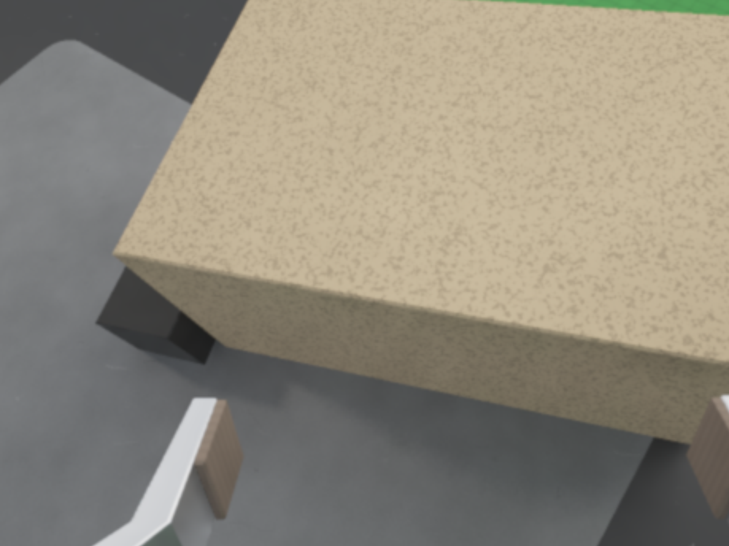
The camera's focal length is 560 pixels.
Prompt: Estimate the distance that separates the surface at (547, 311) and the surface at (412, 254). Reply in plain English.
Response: About 0.039 m.

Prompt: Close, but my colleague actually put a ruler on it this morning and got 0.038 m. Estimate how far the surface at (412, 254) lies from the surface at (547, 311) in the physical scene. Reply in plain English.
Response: It comes to 0.038 m.

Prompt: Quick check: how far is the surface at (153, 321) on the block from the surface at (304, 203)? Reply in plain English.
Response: 0.088 m

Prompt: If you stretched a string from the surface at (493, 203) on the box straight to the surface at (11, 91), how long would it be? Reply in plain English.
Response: It comes to 0.316 m.

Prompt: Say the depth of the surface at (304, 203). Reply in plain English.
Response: 0.162 m.

